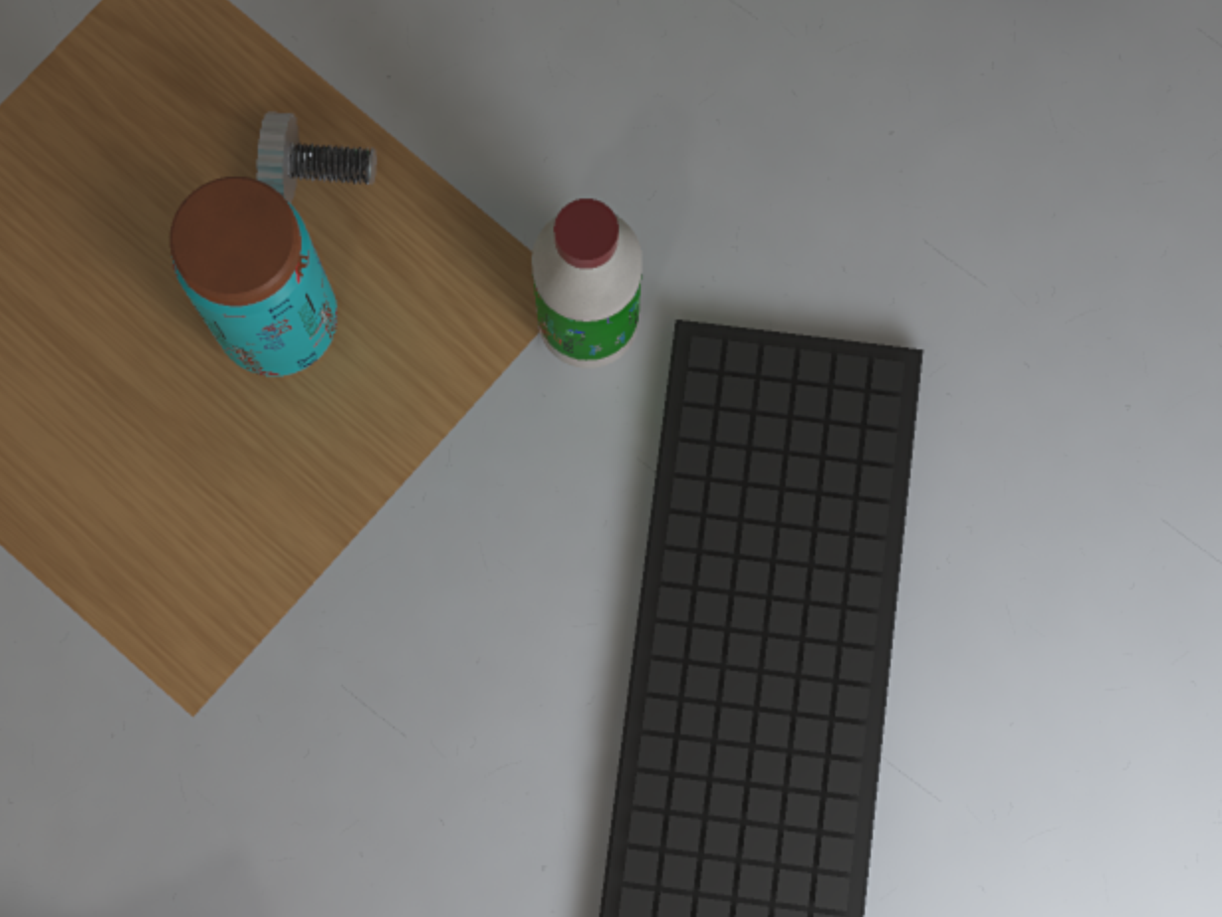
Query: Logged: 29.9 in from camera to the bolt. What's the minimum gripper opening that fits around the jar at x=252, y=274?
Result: 1.8 in.
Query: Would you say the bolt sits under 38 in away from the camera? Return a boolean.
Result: True
